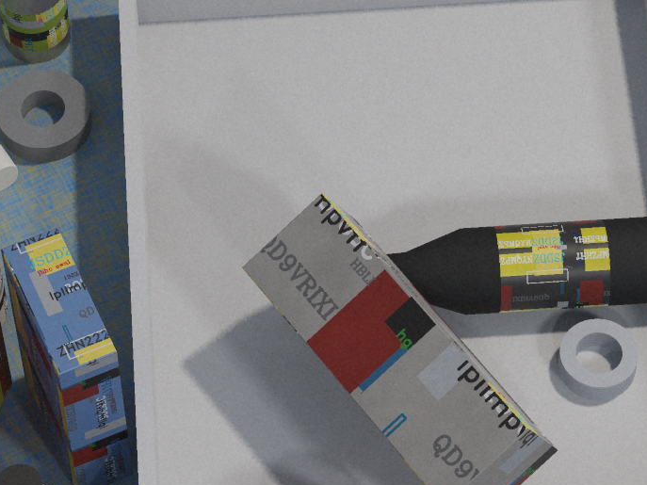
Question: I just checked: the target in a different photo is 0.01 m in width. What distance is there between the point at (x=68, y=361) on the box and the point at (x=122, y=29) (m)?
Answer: Roughly 0.34 m in a straight line.

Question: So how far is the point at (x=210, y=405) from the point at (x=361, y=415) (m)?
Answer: About 0.1 m, straight-line.

